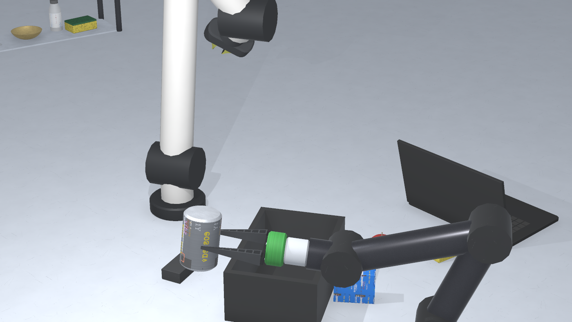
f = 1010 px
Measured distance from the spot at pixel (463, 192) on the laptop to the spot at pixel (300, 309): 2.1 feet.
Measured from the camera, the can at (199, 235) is 7.1 feet away.
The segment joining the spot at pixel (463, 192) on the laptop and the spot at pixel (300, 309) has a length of 2.1 feet.
